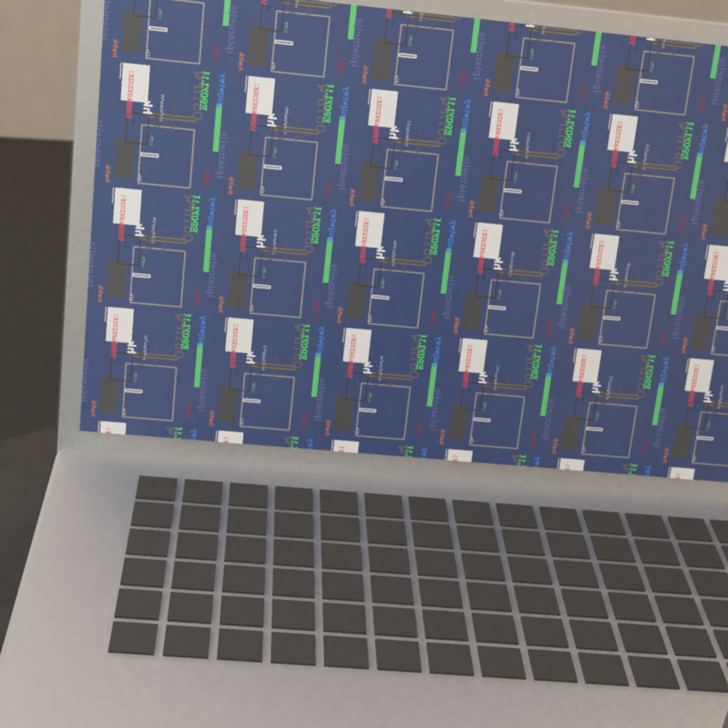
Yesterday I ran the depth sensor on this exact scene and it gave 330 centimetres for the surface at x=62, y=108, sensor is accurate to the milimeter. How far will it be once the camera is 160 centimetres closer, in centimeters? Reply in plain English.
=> It works out to 170 centimetres.
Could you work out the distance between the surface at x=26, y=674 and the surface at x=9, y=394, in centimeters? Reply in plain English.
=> The surface at x=26, y=674 and the surface at x=9, y=394 are 187.6 centimetres apart.
